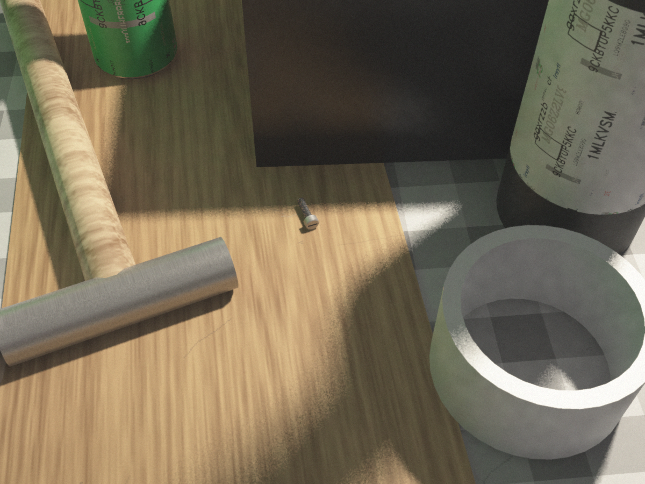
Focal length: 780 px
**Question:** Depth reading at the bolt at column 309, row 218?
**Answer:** 40.9cm.

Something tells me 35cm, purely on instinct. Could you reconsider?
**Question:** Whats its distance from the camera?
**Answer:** 40.9cm.

